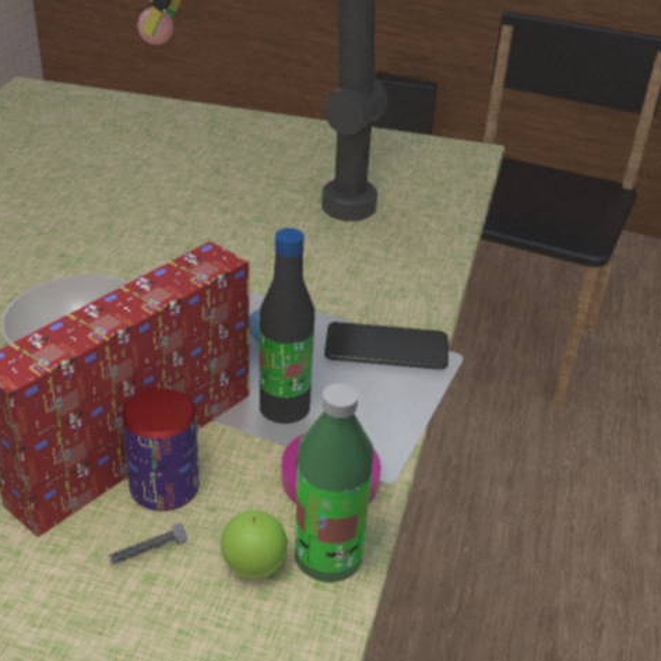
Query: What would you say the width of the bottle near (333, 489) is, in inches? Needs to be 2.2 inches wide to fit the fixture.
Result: 2.5 inches
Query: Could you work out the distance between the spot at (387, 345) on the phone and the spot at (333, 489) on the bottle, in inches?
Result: 15.3 inches
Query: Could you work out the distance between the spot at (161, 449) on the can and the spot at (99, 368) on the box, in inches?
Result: 3.9 inches
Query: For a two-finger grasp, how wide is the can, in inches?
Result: 2.8 inches
